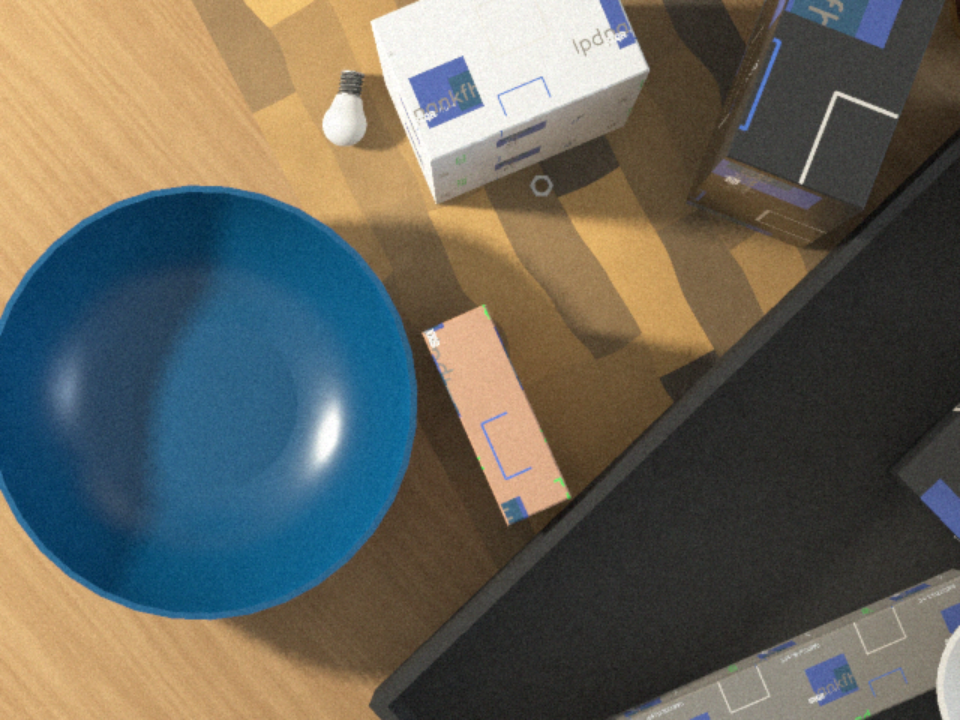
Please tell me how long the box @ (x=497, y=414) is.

approx. 9 cm

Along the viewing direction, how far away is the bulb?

approx. 113 cm

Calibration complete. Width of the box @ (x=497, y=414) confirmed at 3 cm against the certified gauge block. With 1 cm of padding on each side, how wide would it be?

5 cm

